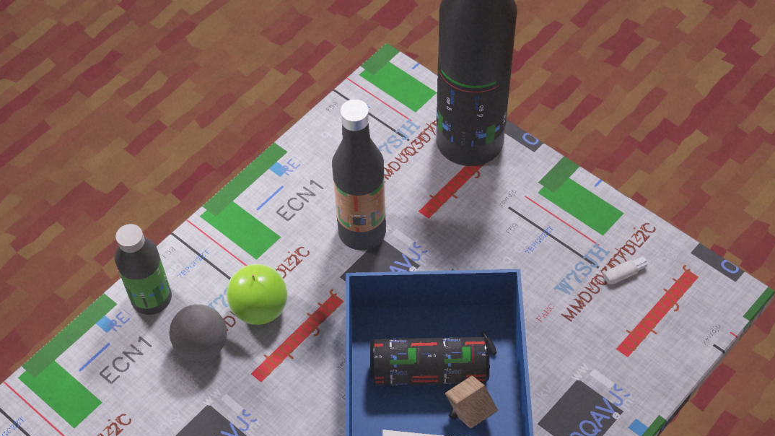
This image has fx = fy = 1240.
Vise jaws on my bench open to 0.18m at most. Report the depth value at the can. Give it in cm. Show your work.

Real size ≈ 5.2 cm
Endpoints: (429, 338), (430, 384)
Size in pixels = √((430 - 429)² + (384 - 338)²) = 46 px
Depth = focal length × real size / size in pixels = 1240 × 5.2 / 46 = 140.2 cm
